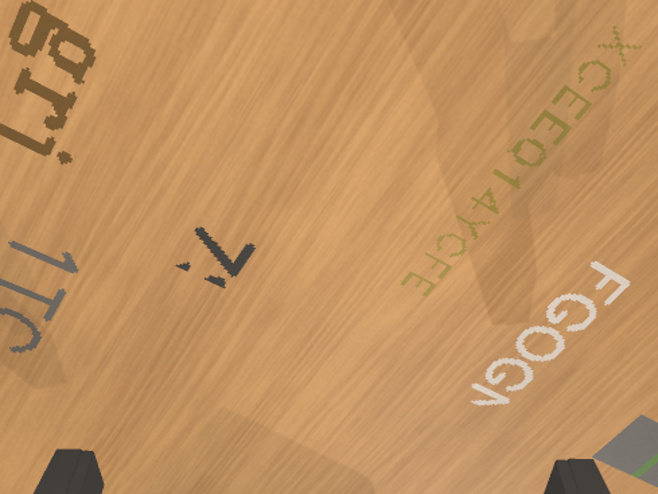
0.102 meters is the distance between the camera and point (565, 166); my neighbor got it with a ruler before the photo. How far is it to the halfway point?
0.051 meters

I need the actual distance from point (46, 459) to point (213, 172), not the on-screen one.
0.069 meters

